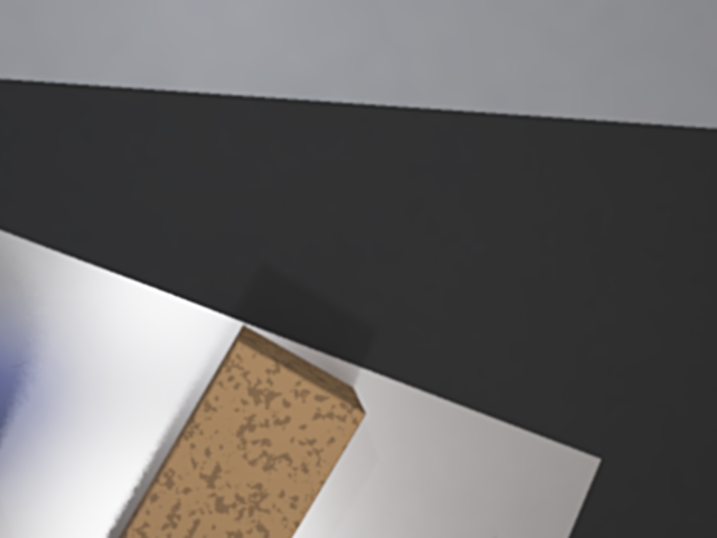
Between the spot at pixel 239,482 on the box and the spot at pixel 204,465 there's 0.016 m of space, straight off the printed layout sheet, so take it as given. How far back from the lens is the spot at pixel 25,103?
Around 0.343 m
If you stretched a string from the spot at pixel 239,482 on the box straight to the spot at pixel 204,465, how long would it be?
0.016 m
